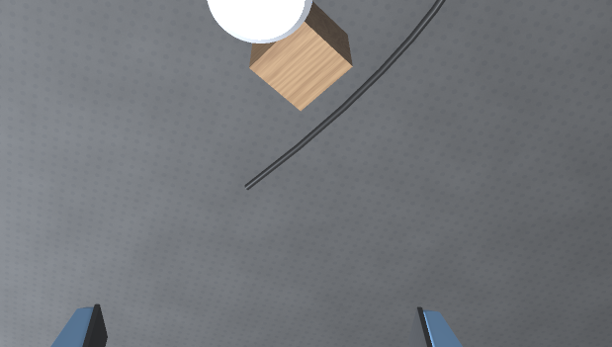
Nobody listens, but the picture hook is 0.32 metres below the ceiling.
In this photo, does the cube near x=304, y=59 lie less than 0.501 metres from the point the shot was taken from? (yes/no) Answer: yes
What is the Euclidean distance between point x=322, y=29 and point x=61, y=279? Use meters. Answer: 0.405
